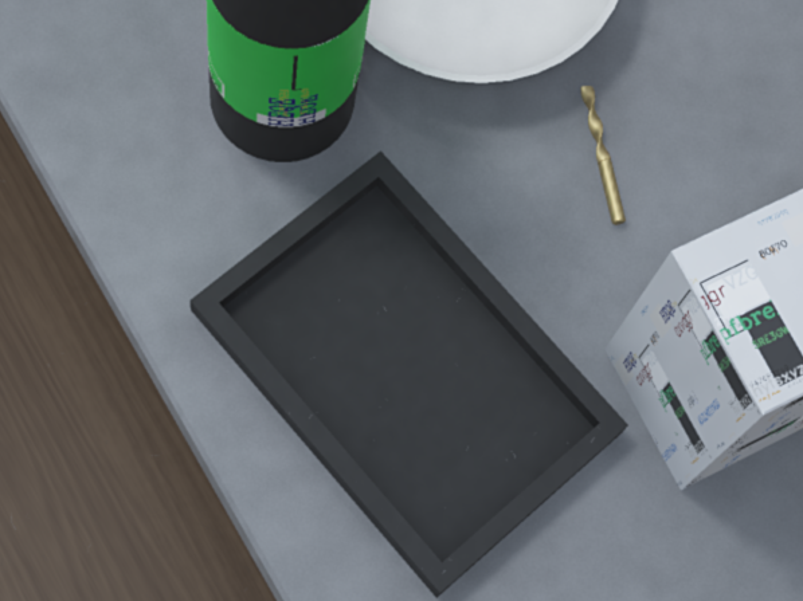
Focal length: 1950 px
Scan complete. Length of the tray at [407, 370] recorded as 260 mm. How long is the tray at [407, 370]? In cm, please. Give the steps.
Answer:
Actual size ≈ 26.0 cm (as stated)
Answer: 26.0 cm
